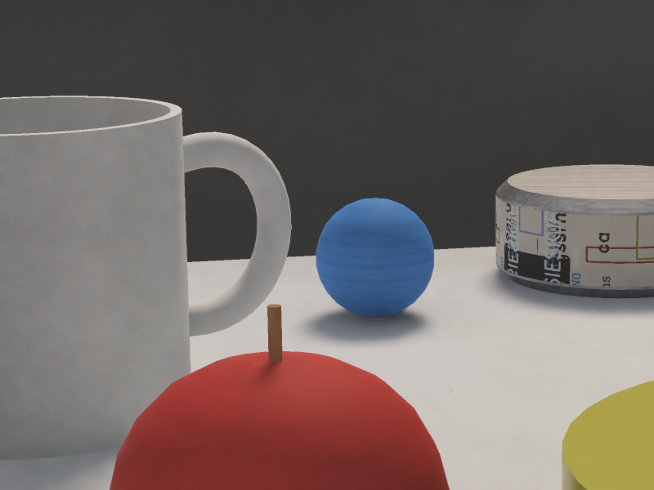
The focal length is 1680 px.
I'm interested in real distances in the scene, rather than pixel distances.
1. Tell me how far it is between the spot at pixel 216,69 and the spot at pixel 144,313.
0.51 meters
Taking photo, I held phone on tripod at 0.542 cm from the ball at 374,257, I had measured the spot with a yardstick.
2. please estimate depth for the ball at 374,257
Roughly 0.542 meters. The 0.542 cm figure must have the wrong number or unit.
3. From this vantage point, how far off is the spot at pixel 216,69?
0.931 meters
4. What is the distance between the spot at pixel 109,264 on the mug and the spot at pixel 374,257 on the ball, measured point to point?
0.138 meters
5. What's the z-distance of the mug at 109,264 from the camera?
0.424 meters
